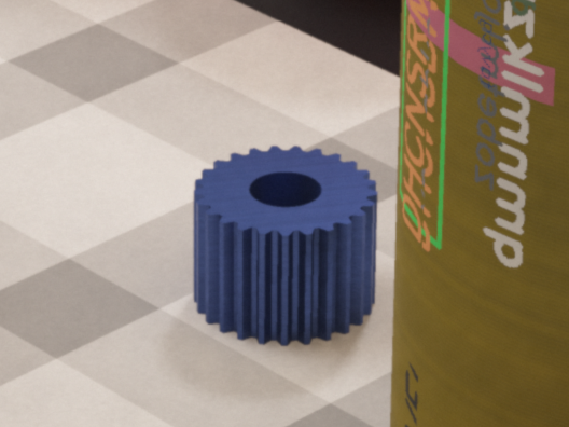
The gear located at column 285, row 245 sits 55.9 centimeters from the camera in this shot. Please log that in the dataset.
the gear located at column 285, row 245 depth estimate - 55.9 centimeters
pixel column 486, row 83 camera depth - 46.4 centimeters
